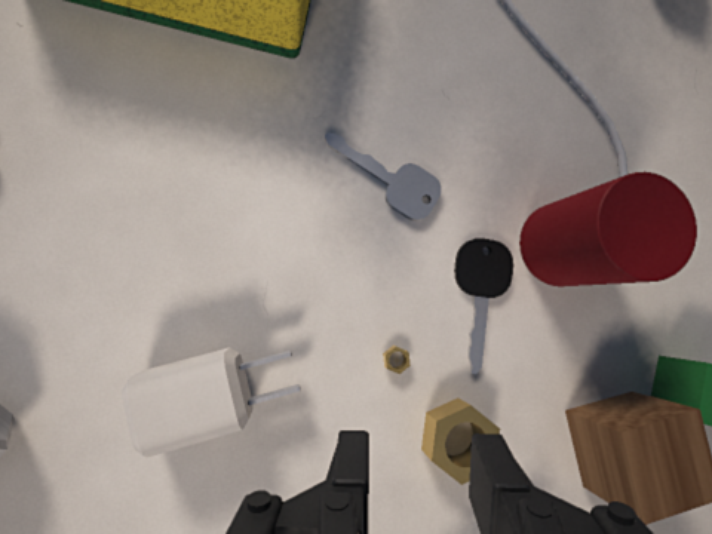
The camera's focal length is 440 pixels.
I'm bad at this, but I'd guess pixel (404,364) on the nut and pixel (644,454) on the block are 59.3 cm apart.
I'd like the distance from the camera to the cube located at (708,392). around 17.4 cm
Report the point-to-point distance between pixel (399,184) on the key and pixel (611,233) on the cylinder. around 7.9 cm
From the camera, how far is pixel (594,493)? around 18.1 cm
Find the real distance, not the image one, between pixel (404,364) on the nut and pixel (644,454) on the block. around 8.9 cm
